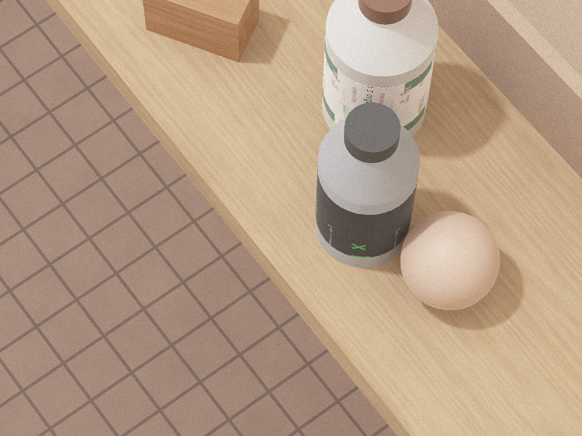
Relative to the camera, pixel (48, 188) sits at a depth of 206.8 cm.
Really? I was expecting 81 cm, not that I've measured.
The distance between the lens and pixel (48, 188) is 206.8 cm.
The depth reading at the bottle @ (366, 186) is 100.1 cm.
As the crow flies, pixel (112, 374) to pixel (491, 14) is 98.8 cm.
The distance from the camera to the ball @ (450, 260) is 103 cm.
